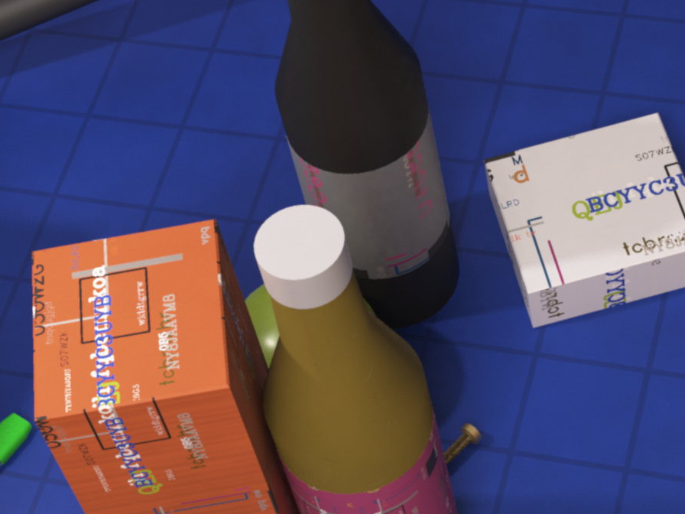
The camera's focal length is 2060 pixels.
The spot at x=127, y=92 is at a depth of 103.4 cm.
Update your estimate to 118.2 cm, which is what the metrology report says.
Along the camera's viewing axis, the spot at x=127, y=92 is 118.2 cm out.
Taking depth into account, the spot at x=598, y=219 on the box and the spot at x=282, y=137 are 20 cm apart.
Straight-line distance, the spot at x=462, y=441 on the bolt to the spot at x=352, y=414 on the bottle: 19.4 cm.
